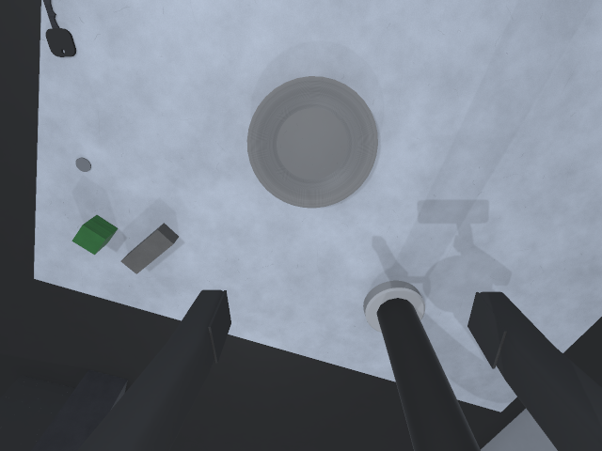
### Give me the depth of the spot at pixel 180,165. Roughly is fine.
40 centimeters.

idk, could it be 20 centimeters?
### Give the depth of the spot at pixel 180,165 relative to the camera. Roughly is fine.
40 centimeters.

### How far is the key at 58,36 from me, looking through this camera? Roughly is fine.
34 centimeters.

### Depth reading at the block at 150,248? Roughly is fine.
43 centimeters.

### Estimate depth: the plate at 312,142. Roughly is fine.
38 centimeters.

